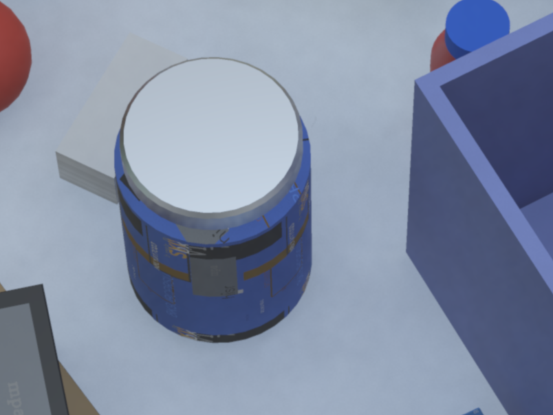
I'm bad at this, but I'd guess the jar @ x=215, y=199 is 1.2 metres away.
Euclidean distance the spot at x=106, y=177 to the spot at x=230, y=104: 0.12 metres.
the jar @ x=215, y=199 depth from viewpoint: 1.37 metres.
